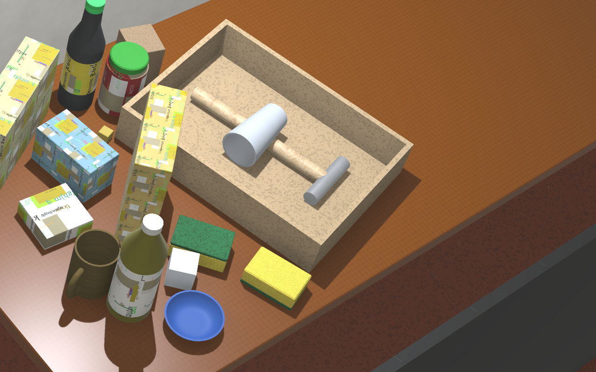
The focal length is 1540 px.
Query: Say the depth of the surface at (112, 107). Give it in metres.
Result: about 2.57 meters
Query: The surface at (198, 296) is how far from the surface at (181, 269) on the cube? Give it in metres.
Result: about 0.05 meters
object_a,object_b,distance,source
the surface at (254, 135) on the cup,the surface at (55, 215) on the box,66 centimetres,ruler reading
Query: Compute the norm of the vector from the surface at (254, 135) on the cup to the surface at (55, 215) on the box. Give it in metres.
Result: 0.66 meters
